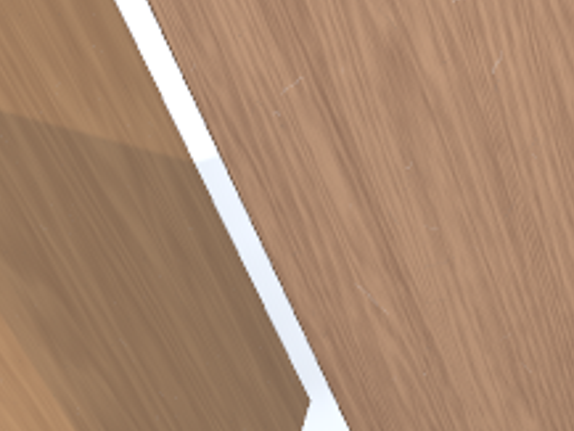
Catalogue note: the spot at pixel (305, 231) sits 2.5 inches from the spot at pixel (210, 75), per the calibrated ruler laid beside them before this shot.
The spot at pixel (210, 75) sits 12.1 inches from the camera.
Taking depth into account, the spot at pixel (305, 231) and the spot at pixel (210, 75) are 2.5 inches apart.
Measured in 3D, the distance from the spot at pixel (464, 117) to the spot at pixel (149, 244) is 23.5 inches.
